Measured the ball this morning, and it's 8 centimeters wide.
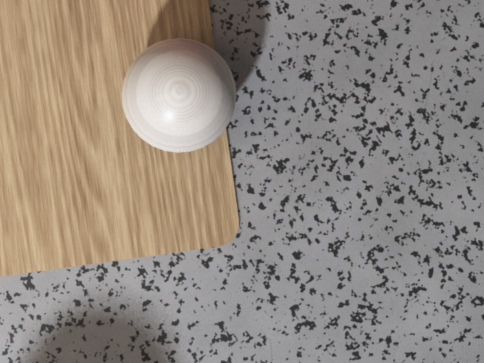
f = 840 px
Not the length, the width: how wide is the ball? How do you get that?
Physical size ≈ 8.0 cm (your figure)
There's nothing to calculate: the width is 8.0 cm.
